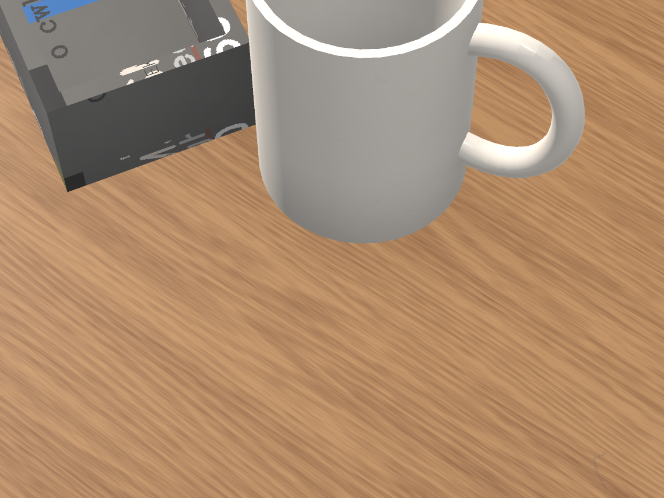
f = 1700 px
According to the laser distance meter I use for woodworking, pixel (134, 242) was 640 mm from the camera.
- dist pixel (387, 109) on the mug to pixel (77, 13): 182 mm
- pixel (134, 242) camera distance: 640 mm
